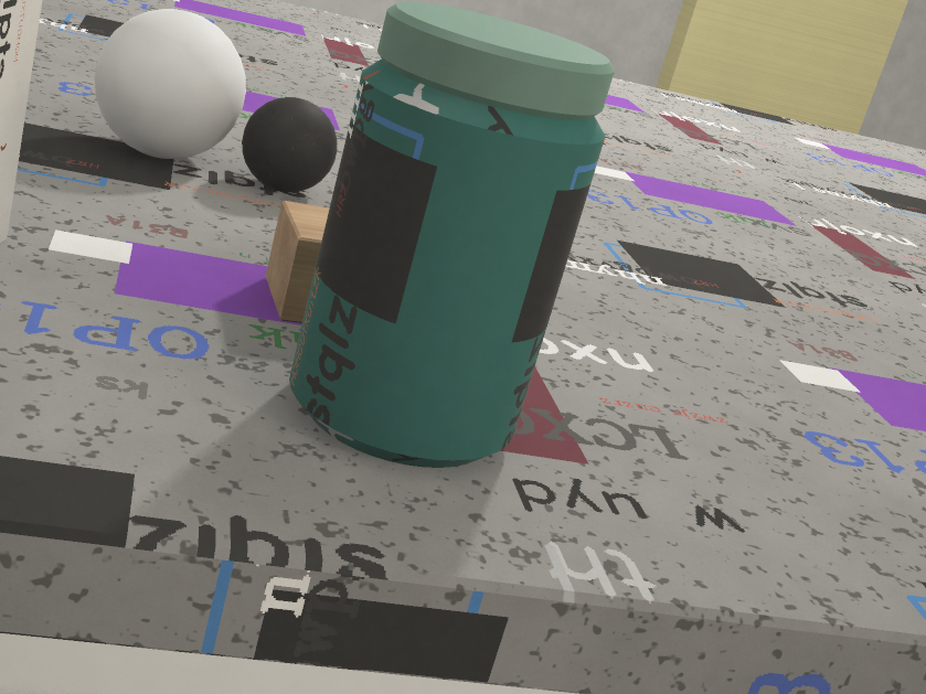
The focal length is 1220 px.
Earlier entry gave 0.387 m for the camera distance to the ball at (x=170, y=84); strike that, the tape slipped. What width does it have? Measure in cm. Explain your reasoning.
Depth ≈ 53.4 cm
Endpoints: (95, 83), (245, 83)
Size in pixels = 245 - 95 = 150 px
Real size = depth * size in pixels / focal length = 53.4 * 150 / 1220 = 6.6 cm
